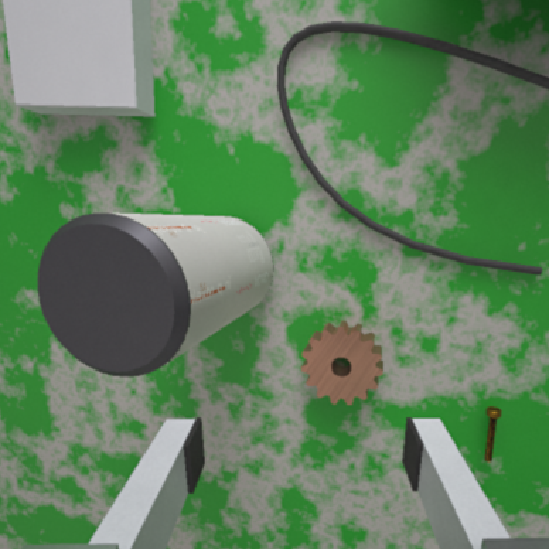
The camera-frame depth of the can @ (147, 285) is 6 inches.
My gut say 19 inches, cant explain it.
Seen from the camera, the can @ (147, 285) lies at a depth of 6 inches.
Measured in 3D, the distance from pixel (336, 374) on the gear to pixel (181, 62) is 9 inches.
